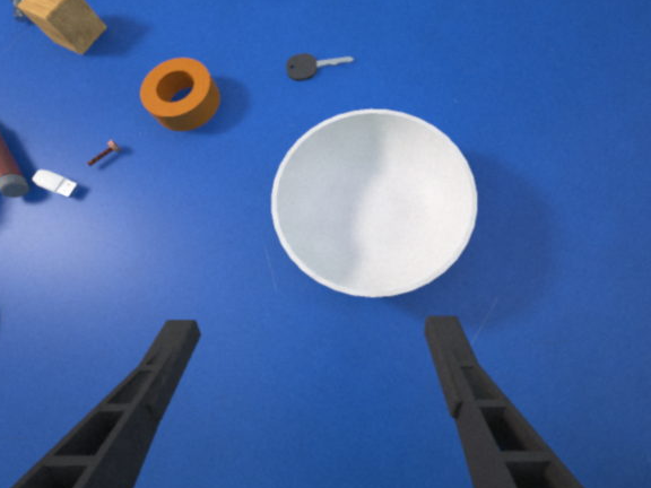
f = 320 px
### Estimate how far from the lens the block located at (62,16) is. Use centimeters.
28.1 cm

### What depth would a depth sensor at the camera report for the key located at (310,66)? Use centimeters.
27.2 cm

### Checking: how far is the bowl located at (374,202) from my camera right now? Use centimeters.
22.9 cm

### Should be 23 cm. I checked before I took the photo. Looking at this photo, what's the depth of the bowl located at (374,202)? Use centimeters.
23 cm

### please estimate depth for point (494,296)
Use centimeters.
20.7 cm

